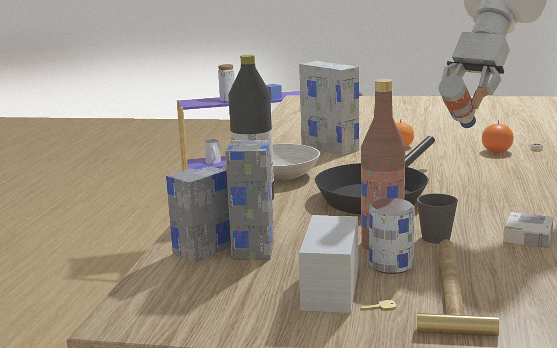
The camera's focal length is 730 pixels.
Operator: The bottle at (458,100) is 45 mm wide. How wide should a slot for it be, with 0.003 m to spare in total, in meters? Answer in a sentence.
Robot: Going by the figure you gave, it's 0.048 m.
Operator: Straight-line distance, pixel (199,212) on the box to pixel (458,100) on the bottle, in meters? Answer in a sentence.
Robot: I get 0.502 m.
